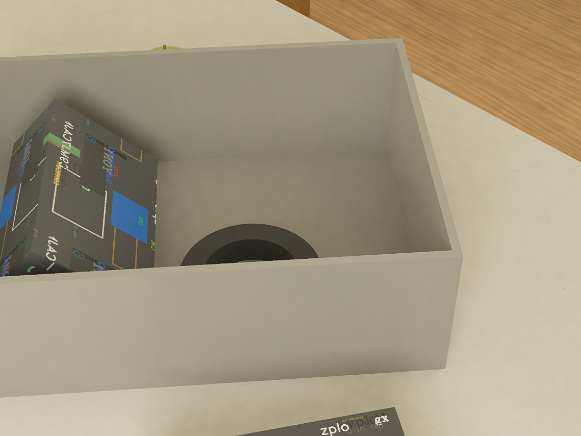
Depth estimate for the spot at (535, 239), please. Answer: 0.844 m.
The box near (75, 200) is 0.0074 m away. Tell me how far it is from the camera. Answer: Roughly 0.738 m. The 0.0074 m figure must have the wrong number or unit.
